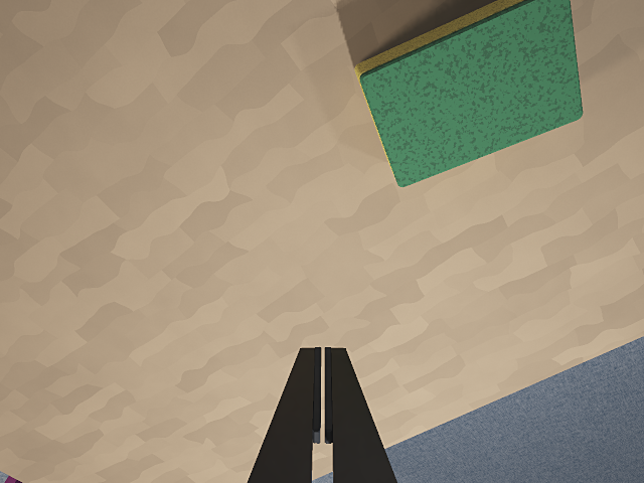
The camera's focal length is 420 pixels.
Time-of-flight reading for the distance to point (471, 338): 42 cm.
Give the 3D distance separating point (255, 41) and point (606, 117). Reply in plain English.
It comes to 25.9 cm.
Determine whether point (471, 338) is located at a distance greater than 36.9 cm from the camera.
yes
